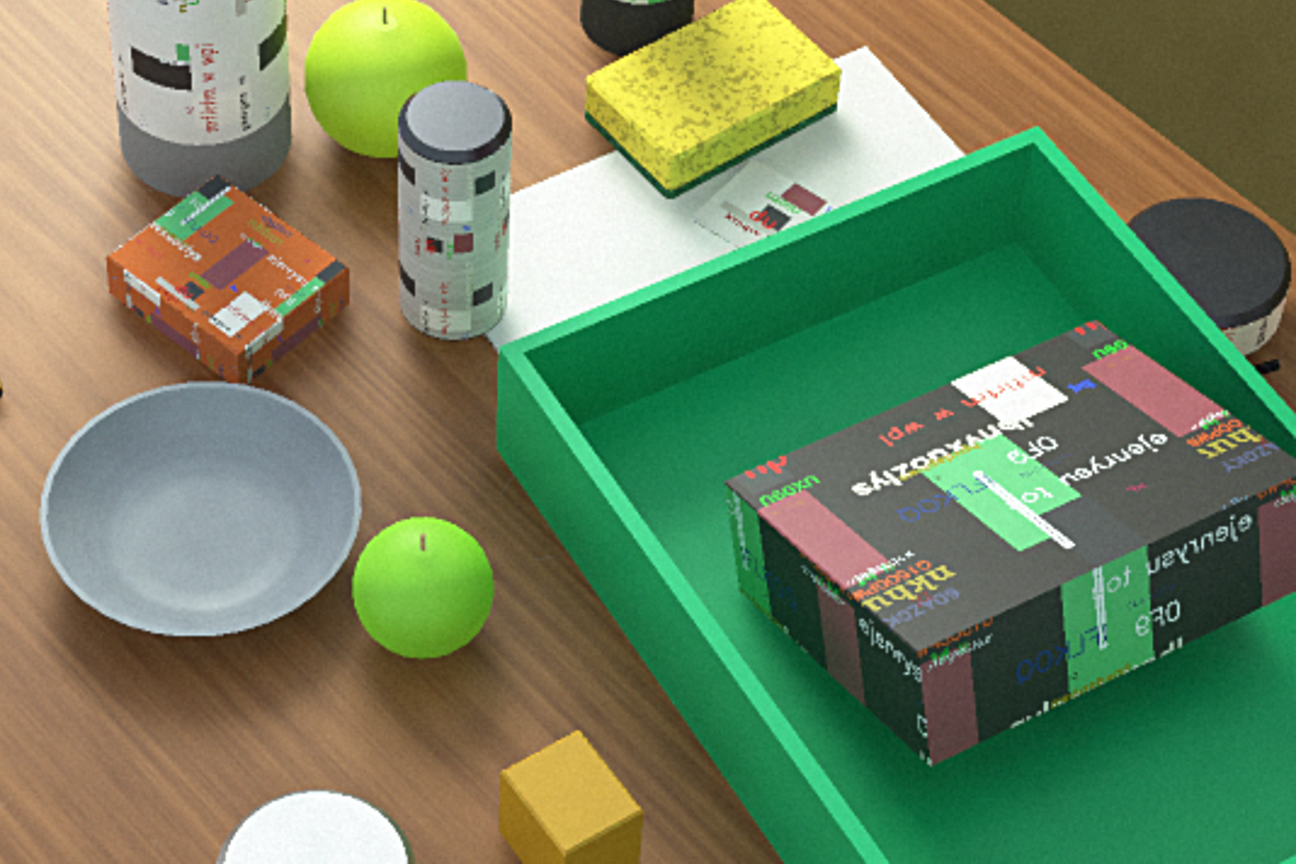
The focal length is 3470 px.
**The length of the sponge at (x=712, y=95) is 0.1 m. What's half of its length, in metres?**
0.05 m

